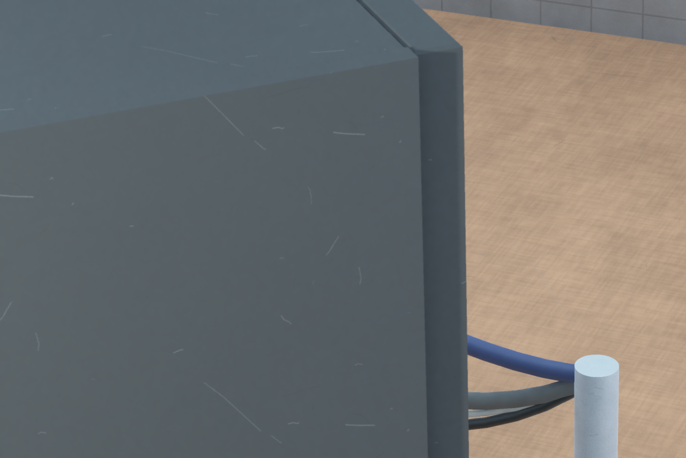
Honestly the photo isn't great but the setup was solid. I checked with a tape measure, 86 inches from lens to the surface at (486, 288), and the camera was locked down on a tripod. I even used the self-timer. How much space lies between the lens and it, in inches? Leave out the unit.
86
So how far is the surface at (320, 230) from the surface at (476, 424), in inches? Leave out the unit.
26.7
